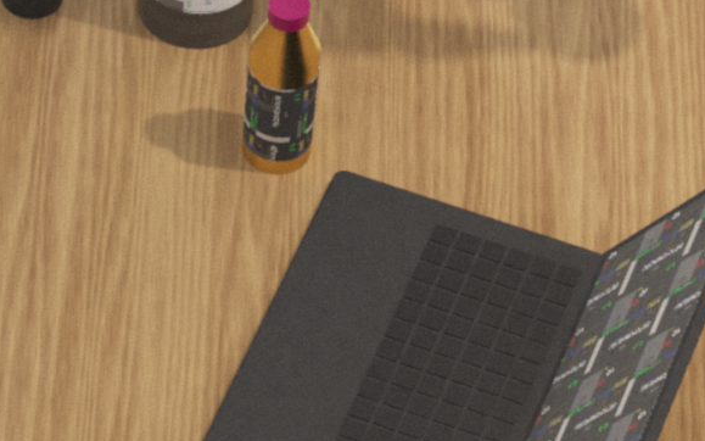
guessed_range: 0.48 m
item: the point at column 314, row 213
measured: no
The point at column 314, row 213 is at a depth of 3.47 m.
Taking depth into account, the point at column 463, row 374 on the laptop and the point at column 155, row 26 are 0.39 m apart.
